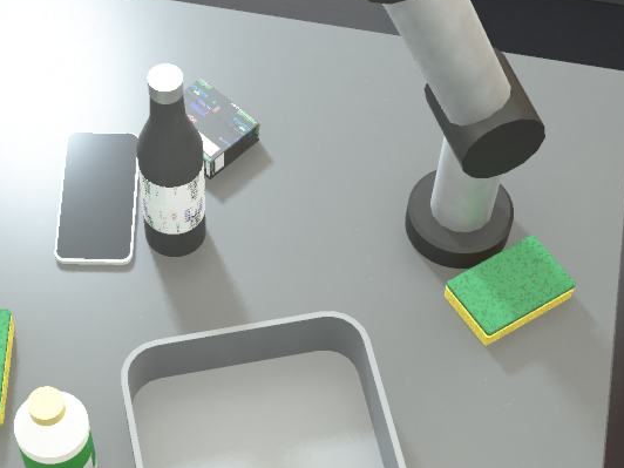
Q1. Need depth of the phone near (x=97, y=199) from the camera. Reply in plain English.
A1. The camera is separated from the phone near (x=97, y=199) by 1388 millimeters.

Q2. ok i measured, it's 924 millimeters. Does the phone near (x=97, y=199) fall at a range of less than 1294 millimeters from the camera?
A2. Yes

